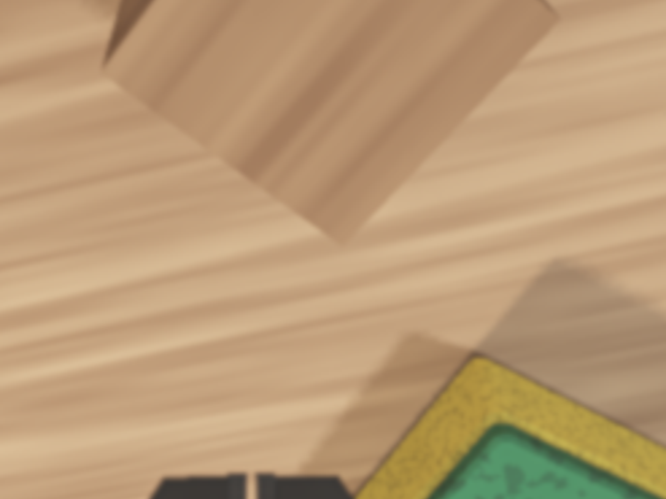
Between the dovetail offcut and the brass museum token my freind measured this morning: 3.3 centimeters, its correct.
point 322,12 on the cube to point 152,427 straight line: 12 centimeters
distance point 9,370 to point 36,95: 6.3 centimeters
